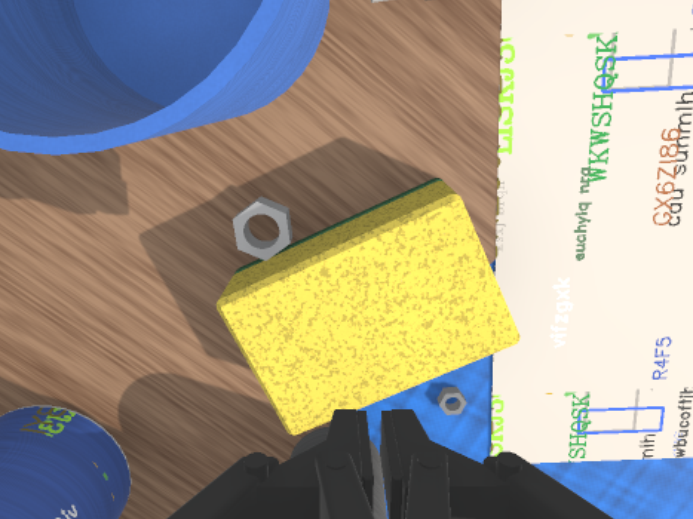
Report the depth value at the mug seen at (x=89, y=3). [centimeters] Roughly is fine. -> 18 cm
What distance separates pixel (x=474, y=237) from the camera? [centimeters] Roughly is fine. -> 17 cm
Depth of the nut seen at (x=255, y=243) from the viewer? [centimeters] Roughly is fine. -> 20 cm
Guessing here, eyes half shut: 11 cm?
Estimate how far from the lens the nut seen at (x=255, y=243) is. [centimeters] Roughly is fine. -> 20 cm
